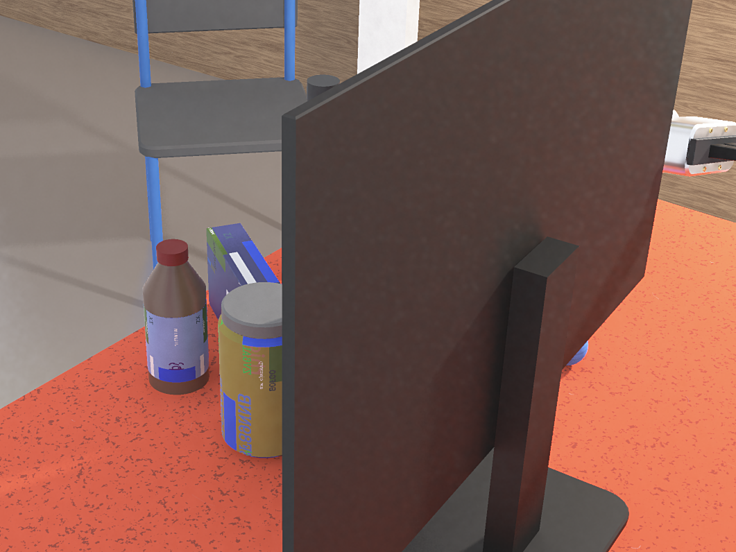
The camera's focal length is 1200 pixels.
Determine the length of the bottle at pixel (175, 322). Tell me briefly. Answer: The overall length of the bottle at pixel (175, 322) works out to 15.7 cm.
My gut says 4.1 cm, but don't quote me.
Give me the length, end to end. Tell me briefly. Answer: The span of the bottle at pixel (175, 322) along its longest direction is 15.7 cm.
